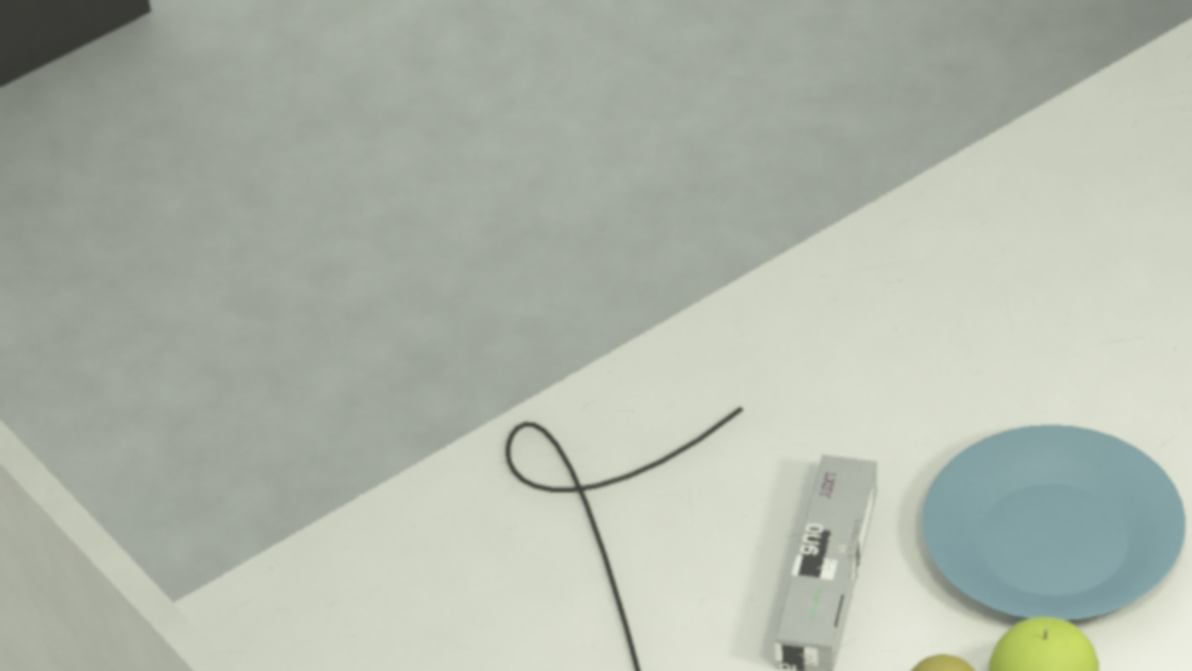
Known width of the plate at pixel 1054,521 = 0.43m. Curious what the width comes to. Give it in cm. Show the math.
Physical span ~ 43.0 cm (as stated)
No estimate is needed, so the answer is 43.0 cm.
